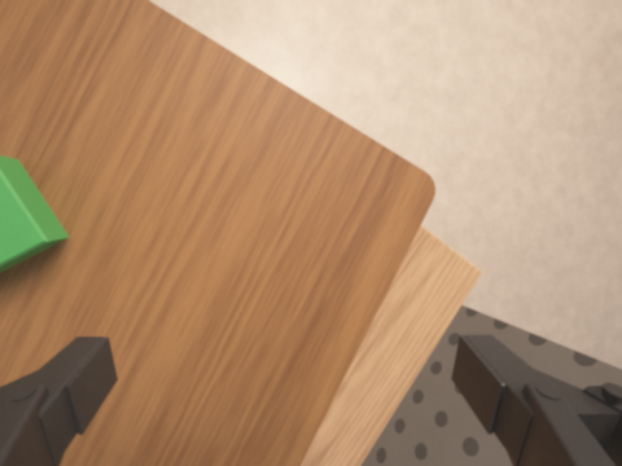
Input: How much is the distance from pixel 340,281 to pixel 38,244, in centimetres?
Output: 18.8
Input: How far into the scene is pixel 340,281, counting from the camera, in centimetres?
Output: 24
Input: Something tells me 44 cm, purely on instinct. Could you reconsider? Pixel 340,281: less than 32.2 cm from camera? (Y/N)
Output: Y
